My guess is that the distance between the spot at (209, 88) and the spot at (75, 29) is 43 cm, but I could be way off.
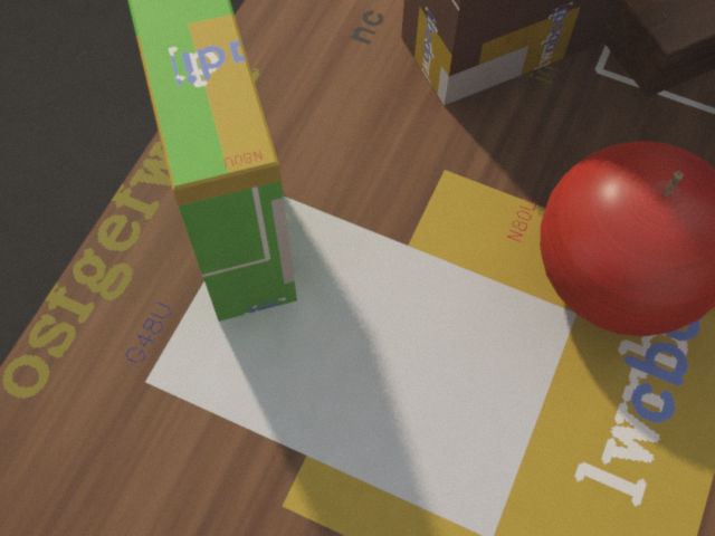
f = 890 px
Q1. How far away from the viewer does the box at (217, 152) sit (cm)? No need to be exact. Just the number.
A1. 23

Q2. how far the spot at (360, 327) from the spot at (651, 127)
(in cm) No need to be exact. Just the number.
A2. 14

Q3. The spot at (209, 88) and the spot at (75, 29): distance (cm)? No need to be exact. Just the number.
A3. 113

